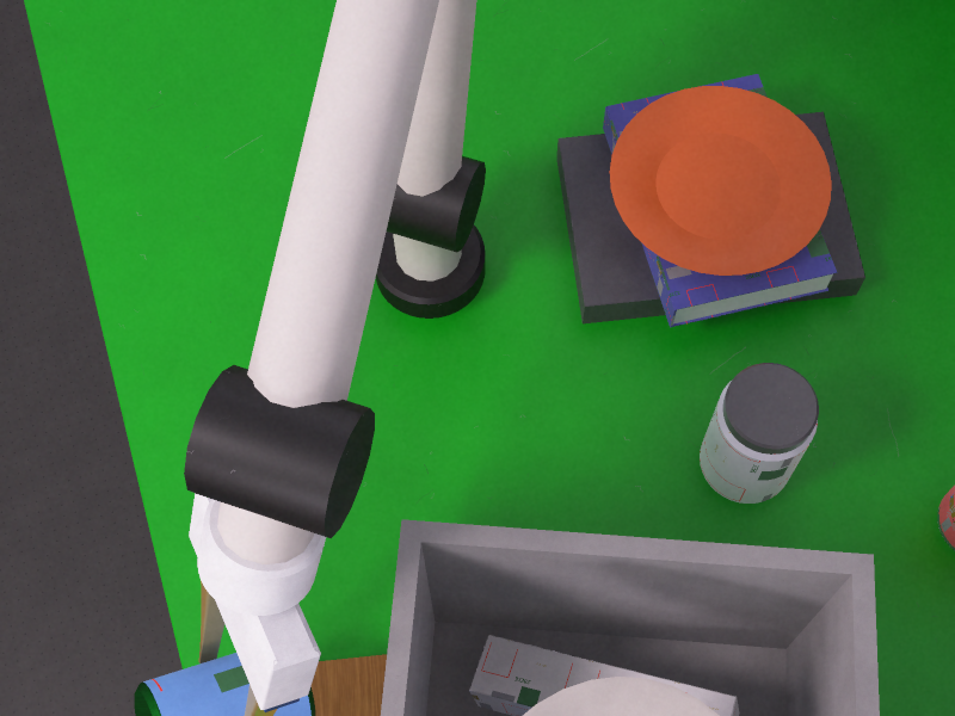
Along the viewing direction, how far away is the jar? About 39.7 inches
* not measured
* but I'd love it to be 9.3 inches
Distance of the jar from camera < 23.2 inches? Nope
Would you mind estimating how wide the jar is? About 2.8 inches
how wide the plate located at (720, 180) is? About 7.1 inches
